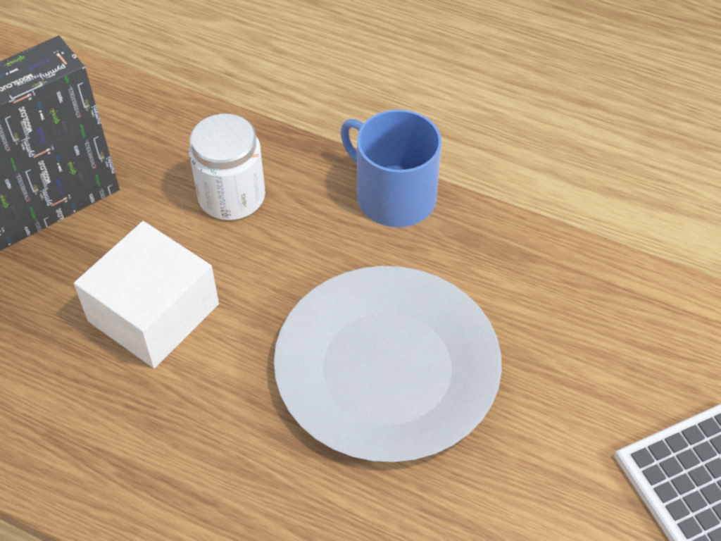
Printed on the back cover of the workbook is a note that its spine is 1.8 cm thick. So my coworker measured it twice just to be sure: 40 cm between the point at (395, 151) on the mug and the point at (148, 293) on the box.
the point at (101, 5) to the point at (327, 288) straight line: 210 cm
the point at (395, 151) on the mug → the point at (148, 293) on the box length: 40 cm
